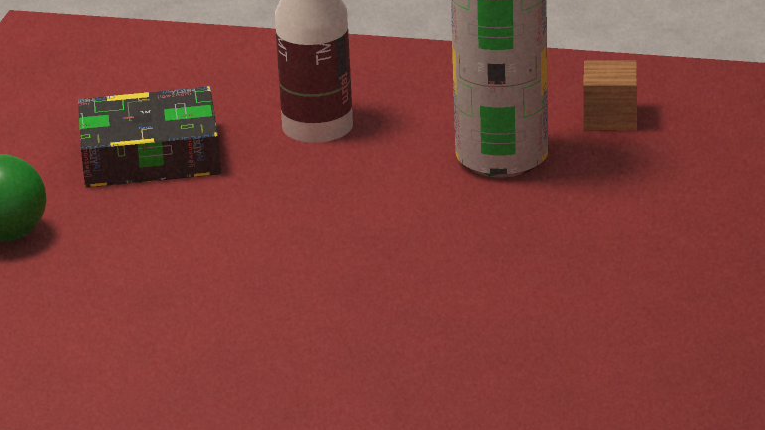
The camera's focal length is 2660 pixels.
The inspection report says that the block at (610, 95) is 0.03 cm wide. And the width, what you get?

About 0.03 m, going by the photo. Is 0.03 cm a typo?

